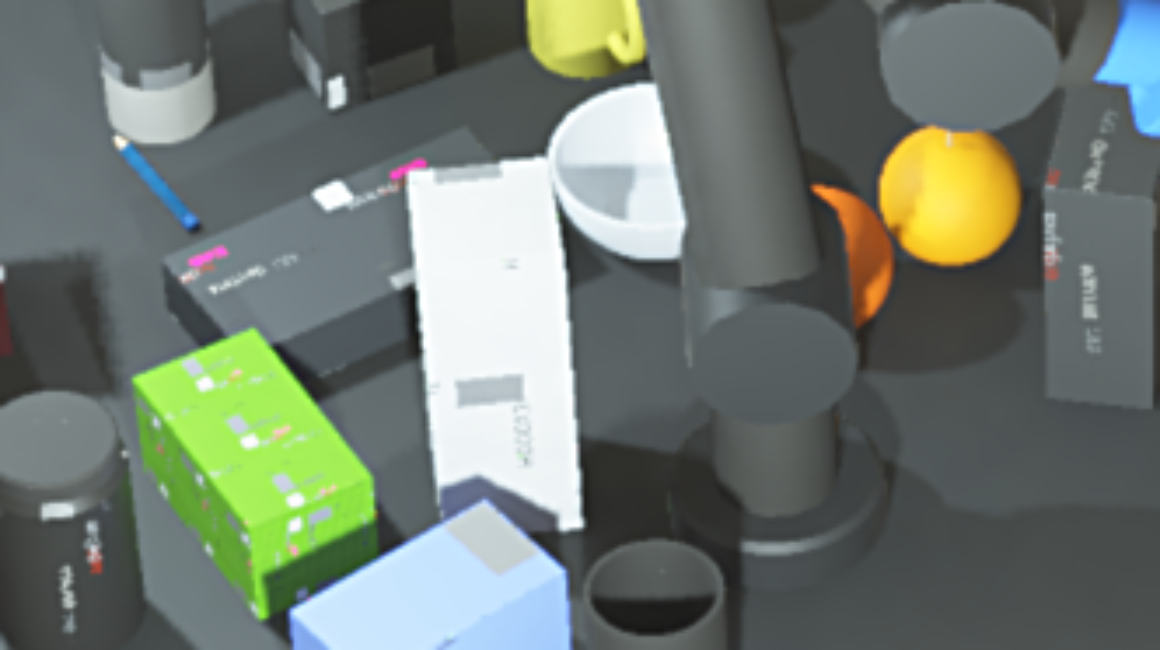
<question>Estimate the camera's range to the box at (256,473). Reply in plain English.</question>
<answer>Around 438 cm.</answer>
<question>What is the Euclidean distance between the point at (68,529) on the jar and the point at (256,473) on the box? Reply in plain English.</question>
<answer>Somewhere around 12 cm.</answer>
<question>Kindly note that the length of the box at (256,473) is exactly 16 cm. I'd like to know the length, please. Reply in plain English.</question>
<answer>I'll go with the given 16 cm.</answer>
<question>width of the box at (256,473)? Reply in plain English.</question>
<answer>10 cm</answer>
